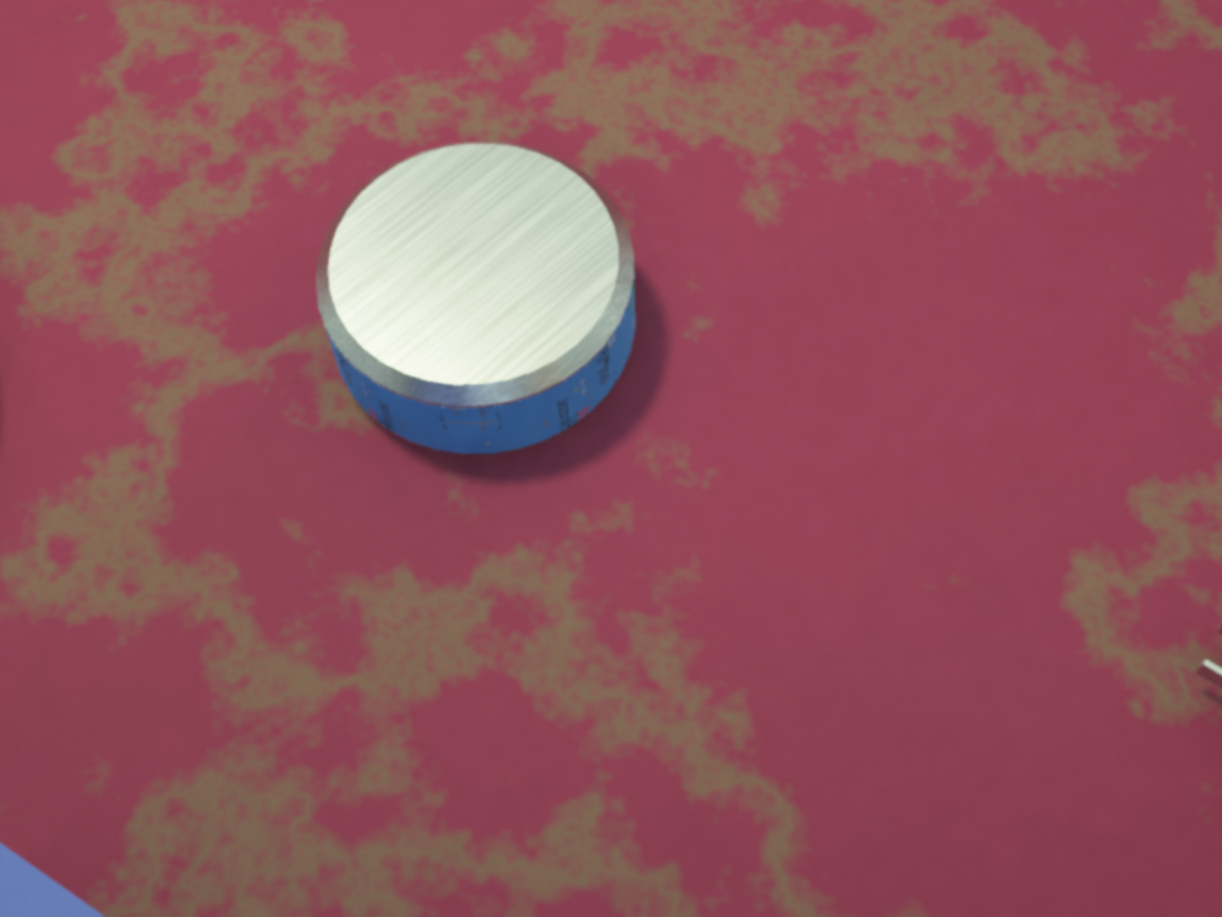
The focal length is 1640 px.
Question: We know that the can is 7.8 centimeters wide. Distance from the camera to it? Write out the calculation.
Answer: Actual span = 7.8 cm (as stated)
Edge pixels: (318, 298), (633, 298)
Apparent span = 633 - 318 = 315 px
Depth = focal length · actual span / apparent span = 1640 · 7.8 / 315 = 40.6 cm
